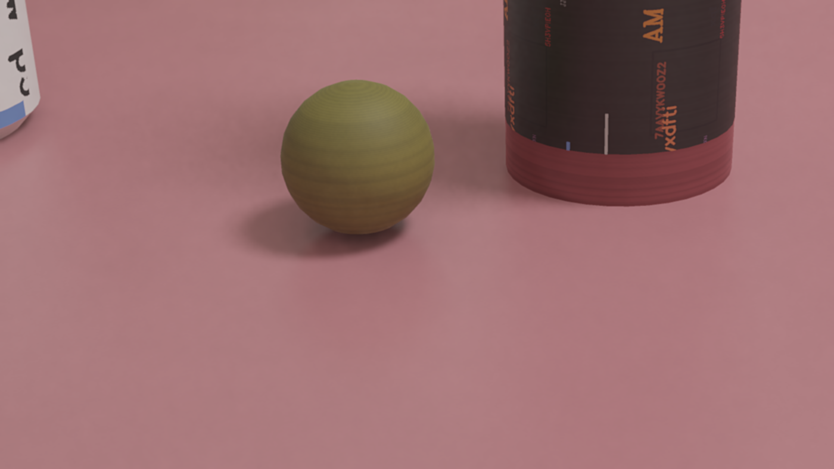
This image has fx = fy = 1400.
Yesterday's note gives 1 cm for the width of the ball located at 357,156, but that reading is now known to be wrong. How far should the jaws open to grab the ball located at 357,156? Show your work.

Depth ≈ 35.3 cm
Opposite edges: (280, 157), (434, 157)
Size in pixels = 434 - 280 = 154 px
Actual size = depth × size in pixels / focal length = 35.3 × 154 / 1400 = 3.9 cm
